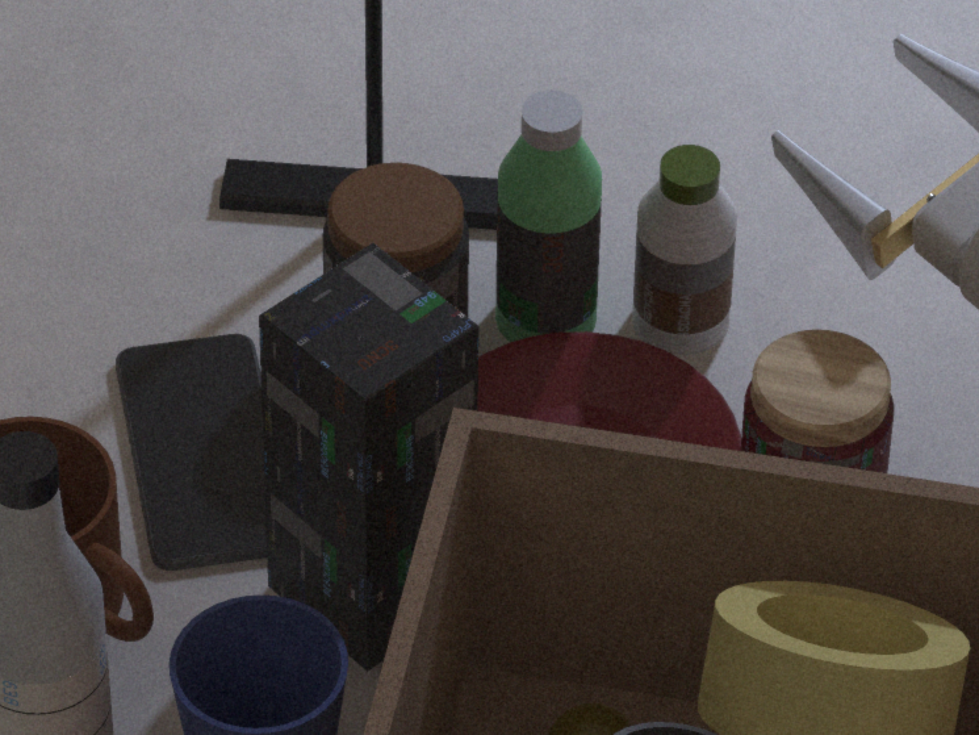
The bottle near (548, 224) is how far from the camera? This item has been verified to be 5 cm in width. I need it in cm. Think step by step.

True size: about 5.0 cm (given)
Edges: (497, 215), (599, 216)
Size in pixels = sqrt((599 - 497)^2 + (216 - 215)^2) = 102 px
Focal length: about 4540 px
Depth = focal length * true size / size in pixels = 4540 * 5.0 / 102 = 222.5 cm
